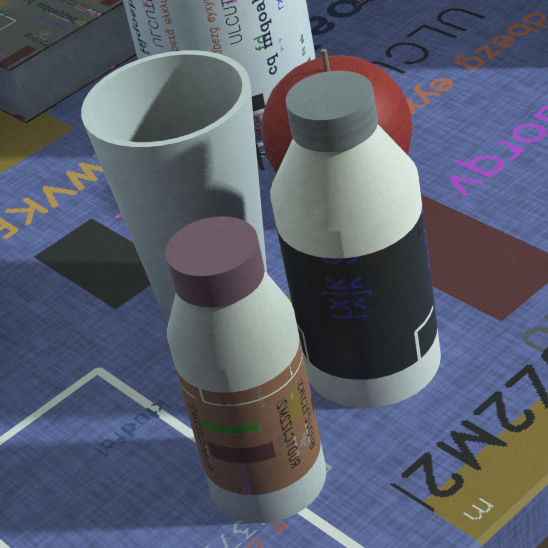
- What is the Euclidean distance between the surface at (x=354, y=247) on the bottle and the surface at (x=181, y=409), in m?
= 0.11
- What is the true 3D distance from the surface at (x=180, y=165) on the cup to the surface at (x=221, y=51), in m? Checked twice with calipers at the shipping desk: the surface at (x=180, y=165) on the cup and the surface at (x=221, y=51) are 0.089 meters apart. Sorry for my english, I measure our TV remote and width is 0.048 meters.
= 0.089
